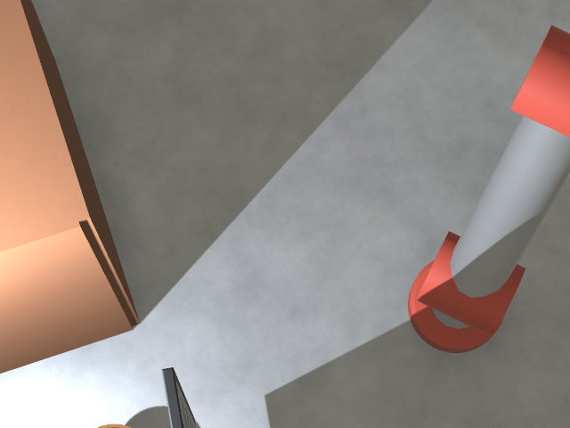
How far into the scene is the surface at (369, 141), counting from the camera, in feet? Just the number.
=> 5.6
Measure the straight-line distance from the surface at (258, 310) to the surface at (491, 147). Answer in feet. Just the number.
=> 0.9
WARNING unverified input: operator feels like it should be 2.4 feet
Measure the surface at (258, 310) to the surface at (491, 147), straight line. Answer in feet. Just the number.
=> 0.9
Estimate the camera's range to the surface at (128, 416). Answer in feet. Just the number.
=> 5.4
